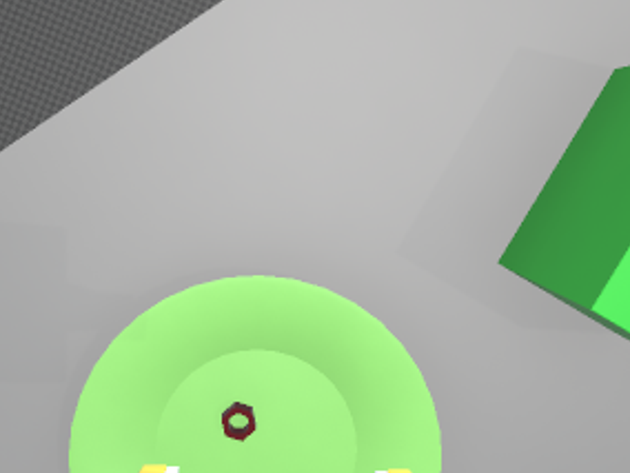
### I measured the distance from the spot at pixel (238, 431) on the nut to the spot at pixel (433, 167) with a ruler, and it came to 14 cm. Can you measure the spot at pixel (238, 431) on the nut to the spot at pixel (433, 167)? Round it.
14 cm

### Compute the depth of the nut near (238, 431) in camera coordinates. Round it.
approximately 31 cm

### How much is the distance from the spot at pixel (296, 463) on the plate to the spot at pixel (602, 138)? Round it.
approximately 18 cm

